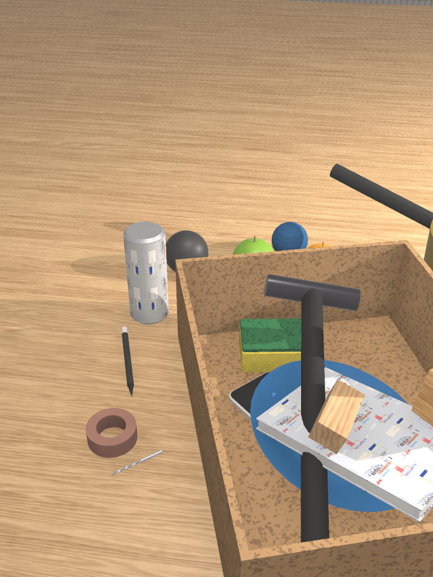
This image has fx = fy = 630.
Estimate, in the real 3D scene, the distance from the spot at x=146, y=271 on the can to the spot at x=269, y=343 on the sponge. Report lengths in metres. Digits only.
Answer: 0.181
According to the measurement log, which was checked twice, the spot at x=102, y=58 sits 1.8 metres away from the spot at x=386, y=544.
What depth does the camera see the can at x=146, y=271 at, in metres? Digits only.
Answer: 0.808
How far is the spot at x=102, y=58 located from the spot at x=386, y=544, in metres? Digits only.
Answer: 1.8
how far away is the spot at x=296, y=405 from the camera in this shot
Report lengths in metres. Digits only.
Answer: 0.649
